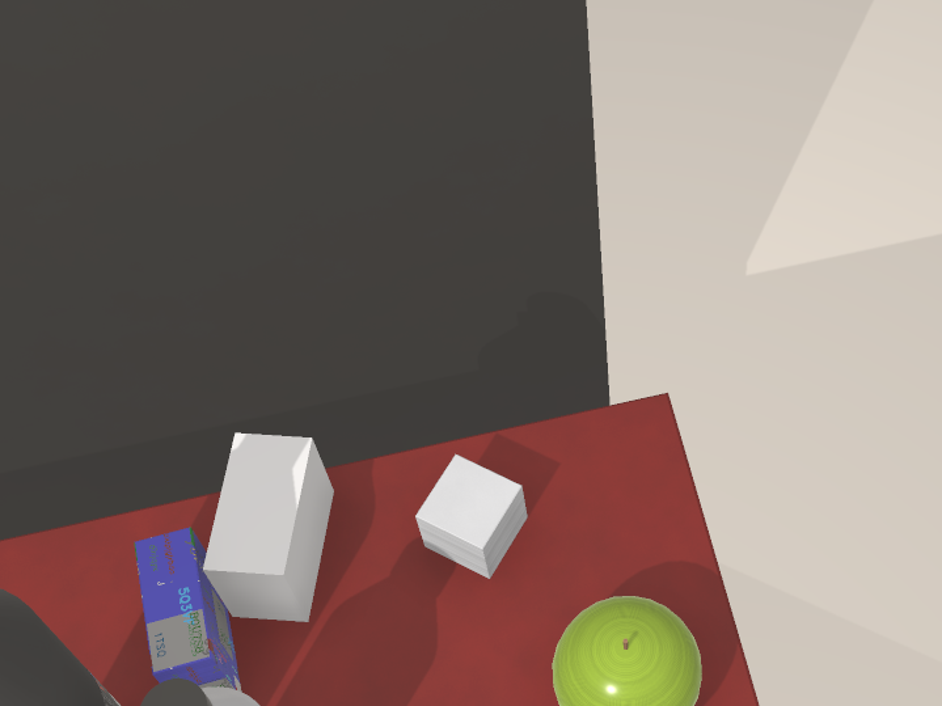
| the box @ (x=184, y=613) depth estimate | 33.5 in |
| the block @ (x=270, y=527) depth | 34.7 in |
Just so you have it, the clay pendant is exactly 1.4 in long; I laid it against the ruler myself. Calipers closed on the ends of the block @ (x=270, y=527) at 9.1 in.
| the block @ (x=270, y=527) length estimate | 9.1 in |
